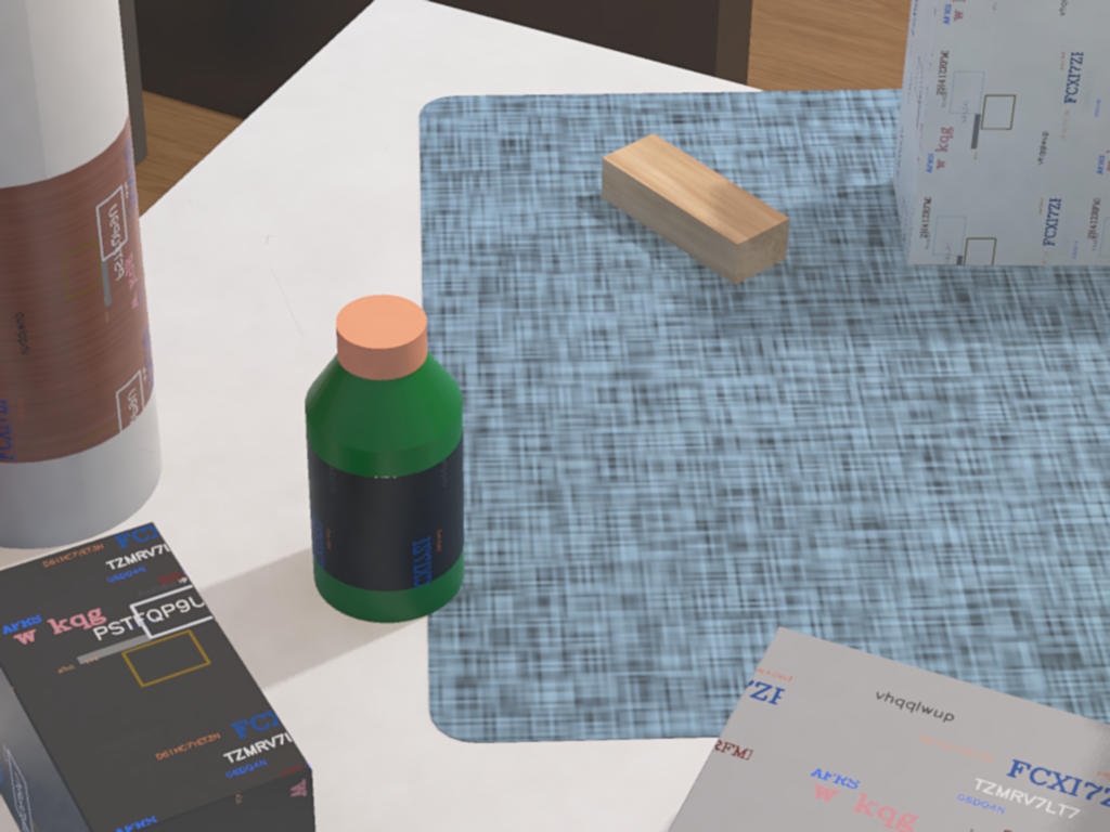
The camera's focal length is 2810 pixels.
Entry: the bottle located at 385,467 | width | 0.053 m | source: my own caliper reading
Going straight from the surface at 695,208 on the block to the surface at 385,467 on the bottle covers 0.261 m.
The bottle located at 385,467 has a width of 0.053 m.
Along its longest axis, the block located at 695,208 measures 0.087 m.
